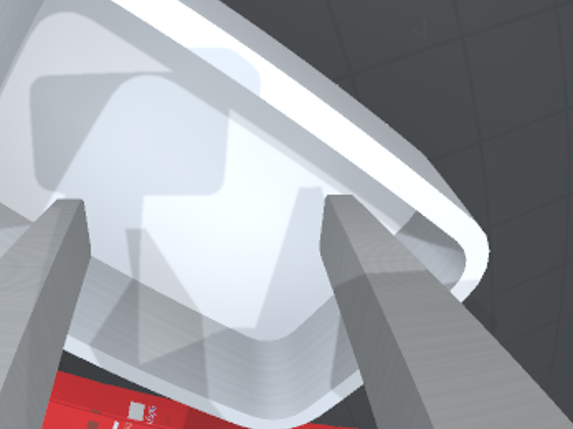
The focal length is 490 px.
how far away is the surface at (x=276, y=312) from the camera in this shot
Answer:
Close to 15.6 cm.
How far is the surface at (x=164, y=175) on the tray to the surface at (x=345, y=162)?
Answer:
Somewhere around 4.8 cm.
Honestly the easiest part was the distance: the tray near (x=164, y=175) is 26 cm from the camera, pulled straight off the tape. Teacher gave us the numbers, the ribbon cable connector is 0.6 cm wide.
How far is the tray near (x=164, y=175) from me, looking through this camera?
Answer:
It's 26 cm away.
